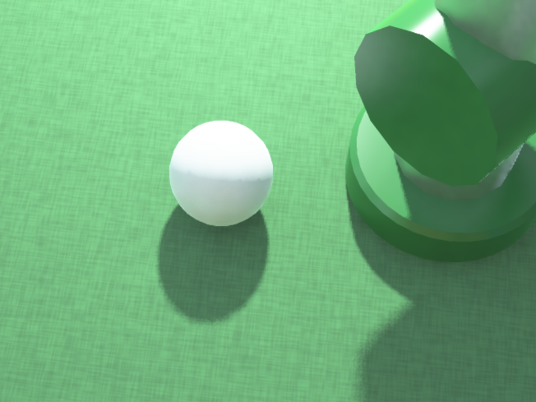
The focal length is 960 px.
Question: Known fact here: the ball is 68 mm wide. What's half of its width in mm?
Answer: 34 mm

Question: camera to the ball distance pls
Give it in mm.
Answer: Approx. 617 mm

